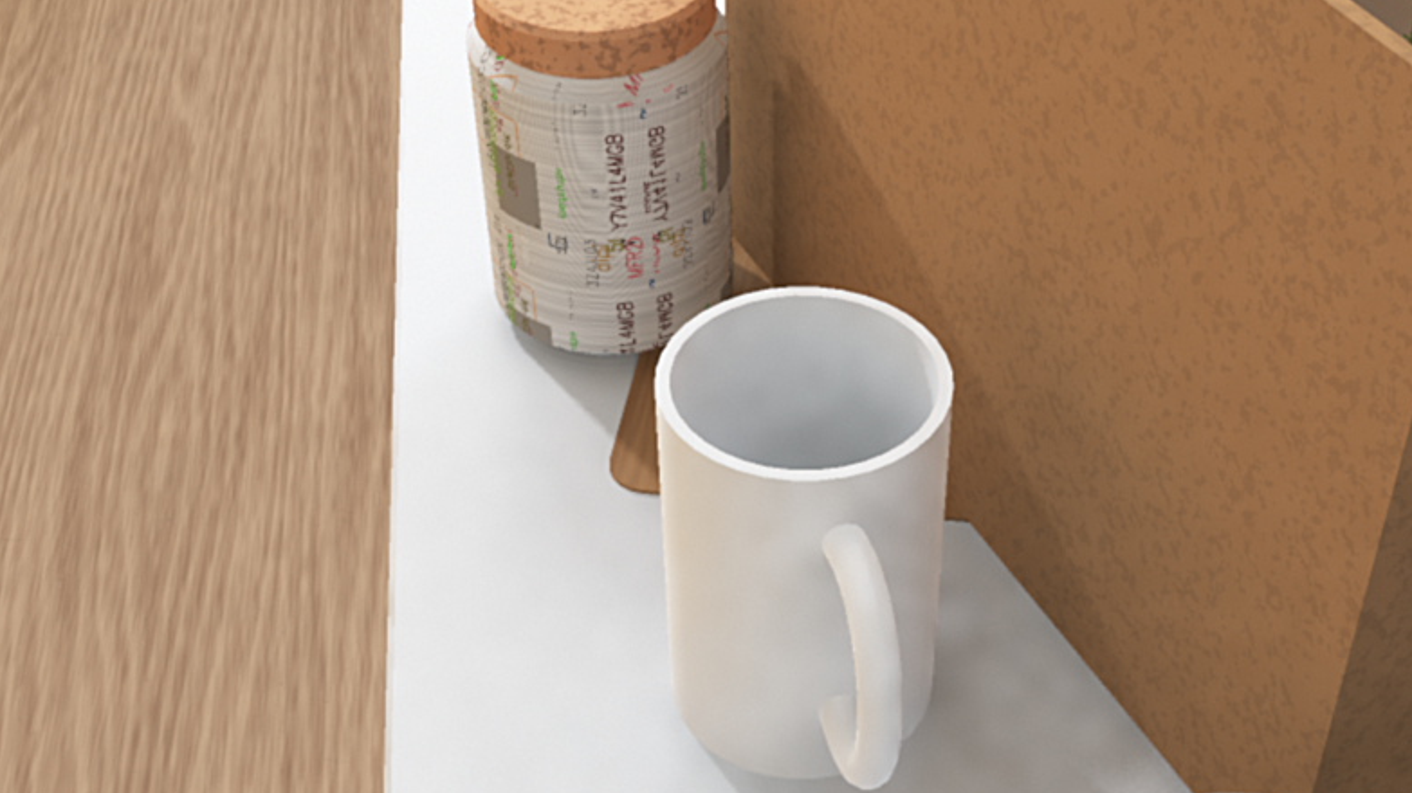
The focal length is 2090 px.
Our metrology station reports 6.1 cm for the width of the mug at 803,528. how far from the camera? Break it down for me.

Physical span ≈ 6.1 cm (given)
Edges: (665, 526), (940, 545)
Apparent span = √((940 − 665)² + (545 − 526)²) = 276 px
Distance = focal length × physical span ÷ apparent span = 2090 × 6.1 ÷ 276 = 46.2 cm
